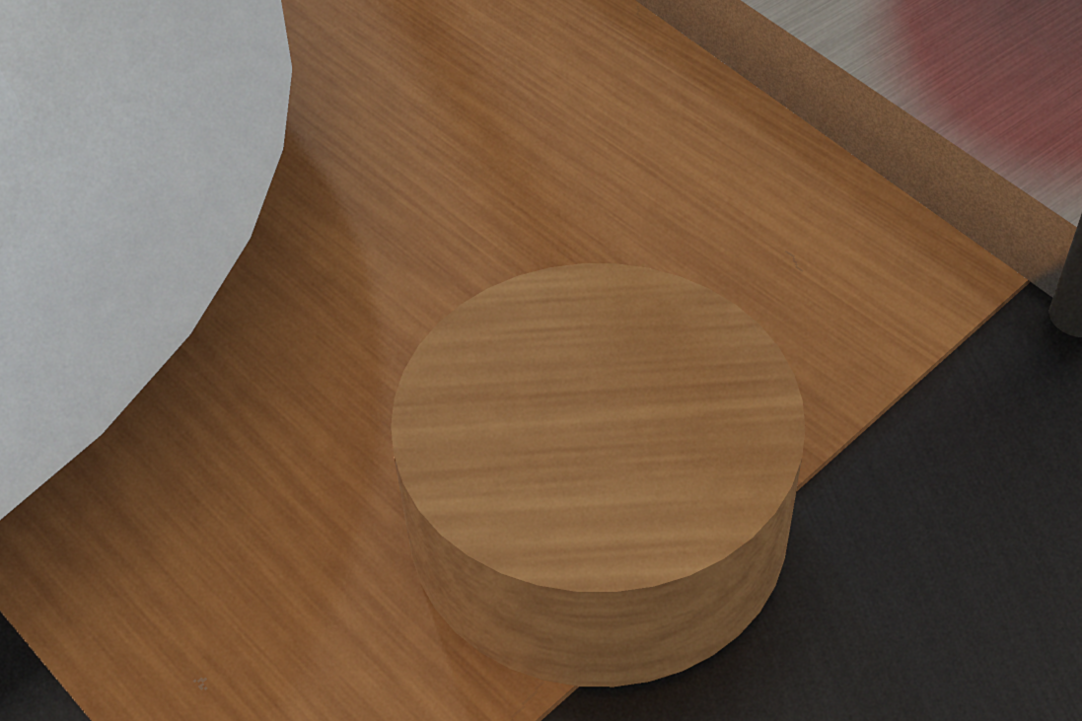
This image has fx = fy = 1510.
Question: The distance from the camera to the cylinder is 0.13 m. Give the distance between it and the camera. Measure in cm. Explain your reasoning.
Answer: Distance from the camera ≈ 13.0 cm (from the question)
No estimate is needed, so the answer is 13.0 cm.
